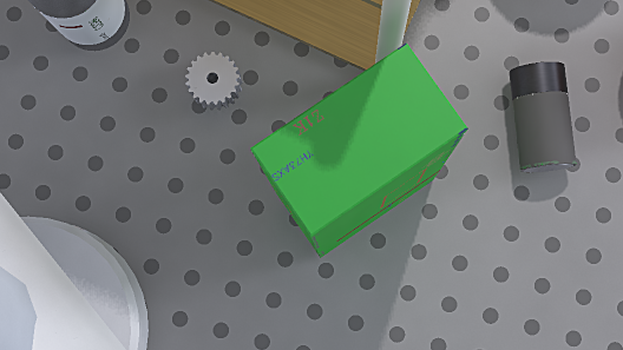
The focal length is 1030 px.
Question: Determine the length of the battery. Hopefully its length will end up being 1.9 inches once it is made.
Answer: About 2.5 inches.

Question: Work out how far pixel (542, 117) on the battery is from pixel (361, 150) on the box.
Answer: About 7.4 inches.

